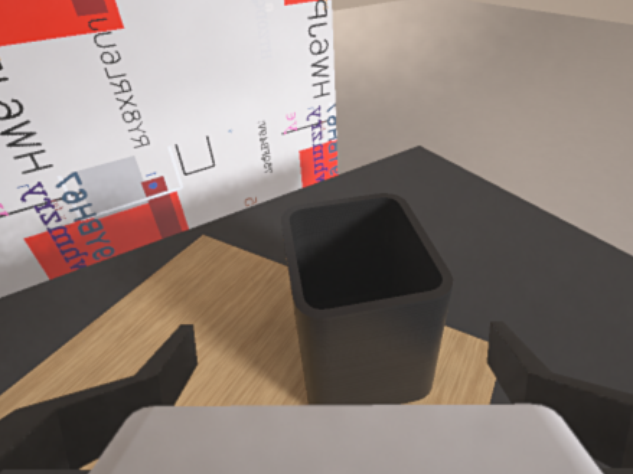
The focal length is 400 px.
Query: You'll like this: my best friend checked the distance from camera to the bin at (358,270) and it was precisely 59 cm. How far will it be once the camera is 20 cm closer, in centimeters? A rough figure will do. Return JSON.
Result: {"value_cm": 39}
